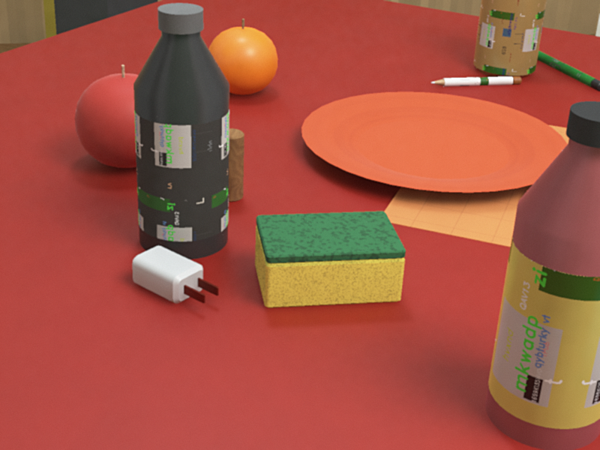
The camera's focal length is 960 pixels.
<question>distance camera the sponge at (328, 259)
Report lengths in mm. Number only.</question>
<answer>617</answer>
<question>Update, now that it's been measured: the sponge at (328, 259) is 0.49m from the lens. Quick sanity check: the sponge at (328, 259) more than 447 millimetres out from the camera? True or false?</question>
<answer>True</answer>
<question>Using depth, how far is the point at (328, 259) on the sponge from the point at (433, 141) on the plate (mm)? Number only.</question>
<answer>248</answer>
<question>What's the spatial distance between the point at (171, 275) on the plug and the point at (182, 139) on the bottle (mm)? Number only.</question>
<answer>73</answer>
